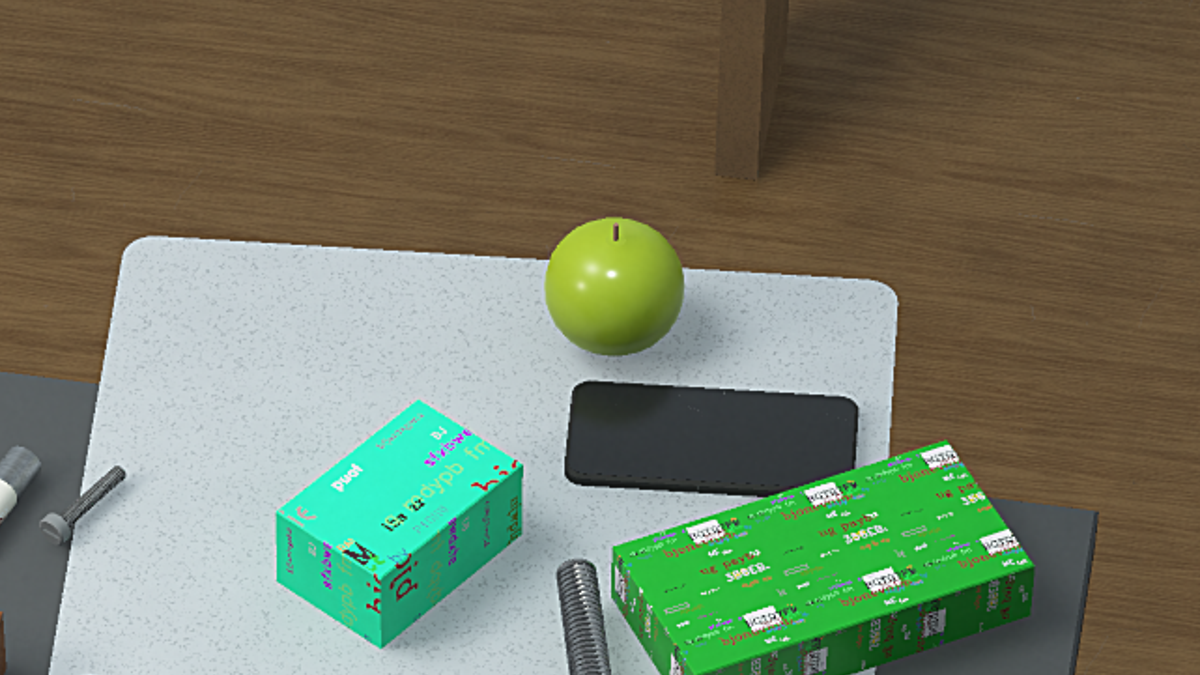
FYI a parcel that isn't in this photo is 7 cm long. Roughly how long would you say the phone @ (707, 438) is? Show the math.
Depth ≈ 328.9 cm
Edges: (568, 432), (855, 450)
Size in pixels = √((855 − 568)² + (450 − 432)²) = 288 px
Focal length ≈ 6730 px
Physical size = depth × size in pixels / focal length = 328.9 × 288 / 6730 = 14.1 cm
